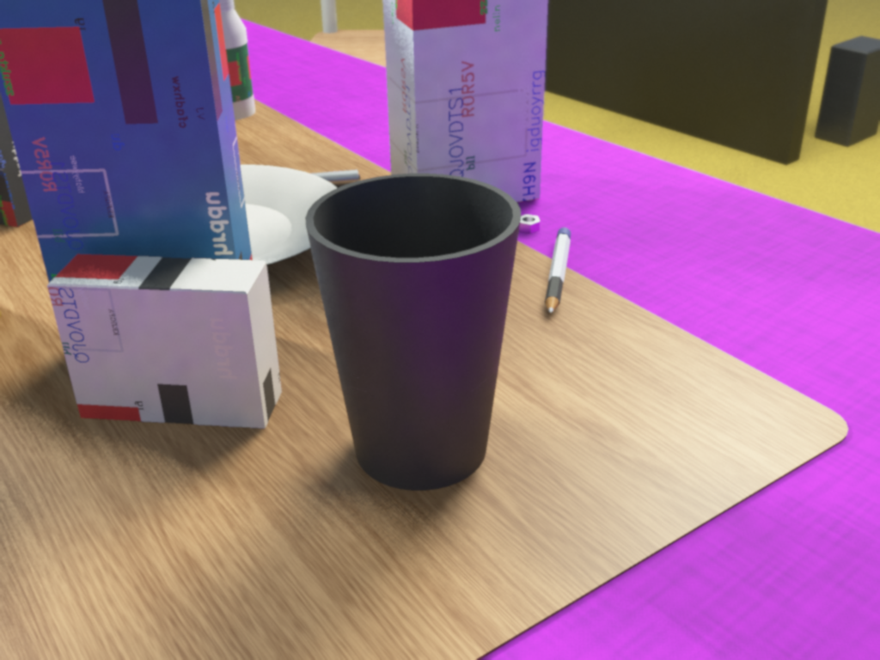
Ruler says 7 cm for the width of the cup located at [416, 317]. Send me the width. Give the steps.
Physical size ≈ 7.0 cm (given)
There's nothing to calculate: the width is 7.0 cm.
